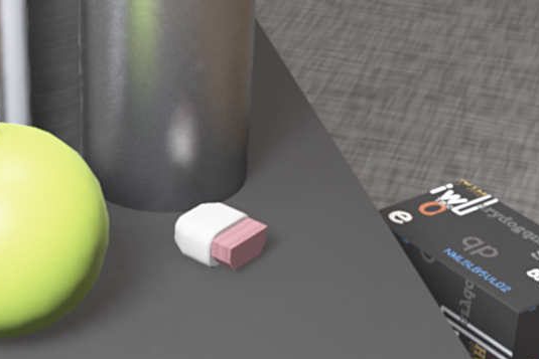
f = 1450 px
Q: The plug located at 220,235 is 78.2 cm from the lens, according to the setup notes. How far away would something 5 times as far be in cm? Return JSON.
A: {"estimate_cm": 391}
